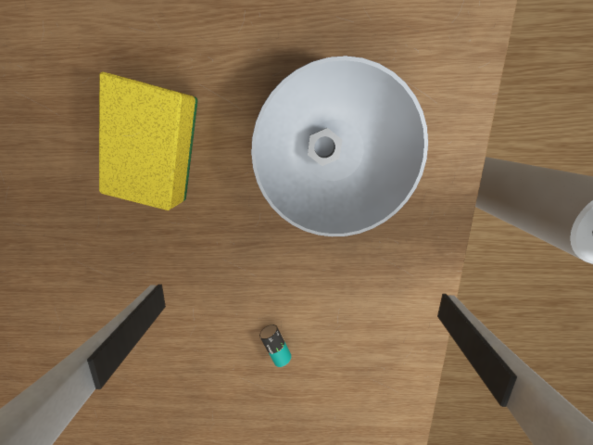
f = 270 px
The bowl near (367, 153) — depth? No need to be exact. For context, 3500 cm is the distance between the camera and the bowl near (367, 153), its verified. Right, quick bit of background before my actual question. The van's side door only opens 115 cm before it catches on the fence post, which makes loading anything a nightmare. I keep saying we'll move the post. 3500 cm can't be right. It looks like about 29 cm.
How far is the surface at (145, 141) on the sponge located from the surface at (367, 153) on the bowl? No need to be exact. 22 cm
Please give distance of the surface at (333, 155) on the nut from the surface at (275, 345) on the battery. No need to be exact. 25 cm
